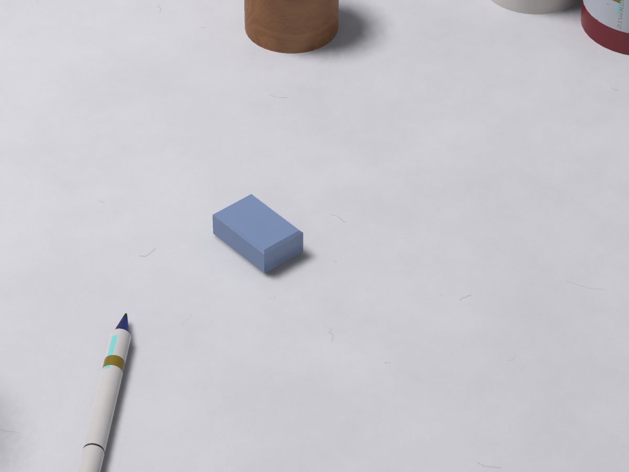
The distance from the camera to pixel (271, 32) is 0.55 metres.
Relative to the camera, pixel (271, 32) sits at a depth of 0.55 metres.
